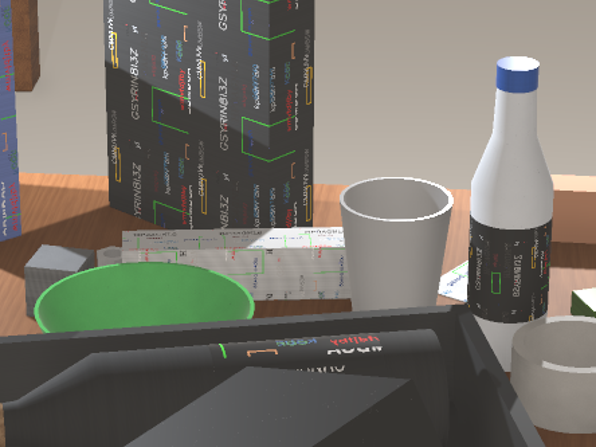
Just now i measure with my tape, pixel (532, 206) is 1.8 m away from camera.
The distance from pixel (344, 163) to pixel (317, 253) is 2.3 m.
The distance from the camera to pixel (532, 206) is 1.8 m.
